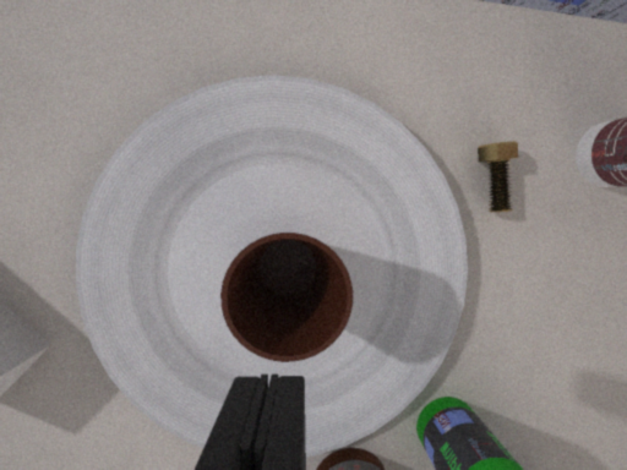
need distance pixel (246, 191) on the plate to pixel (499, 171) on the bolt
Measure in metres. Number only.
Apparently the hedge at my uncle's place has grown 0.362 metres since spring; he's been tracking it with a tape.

0.175

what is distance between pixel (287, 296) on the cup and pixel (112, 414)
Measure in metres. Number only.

0.157

